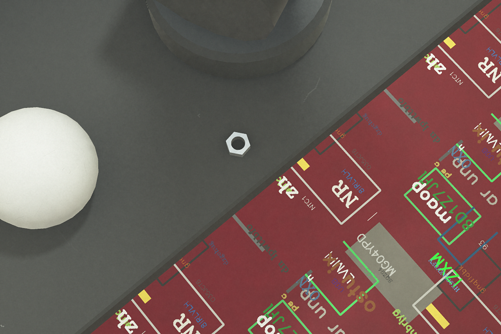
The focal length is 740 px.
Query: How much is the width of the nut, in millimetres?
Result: It's about 13 millimeters across.
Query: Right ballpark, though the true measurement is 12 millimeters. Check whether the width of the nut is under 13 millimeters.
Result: Yes
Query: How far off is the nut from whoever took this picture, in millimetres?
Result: It's 408 millimeters away.
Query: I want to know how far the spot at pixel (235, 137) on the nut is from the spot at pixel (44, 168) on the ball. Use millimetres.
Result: Straight line: 108 millimeters.
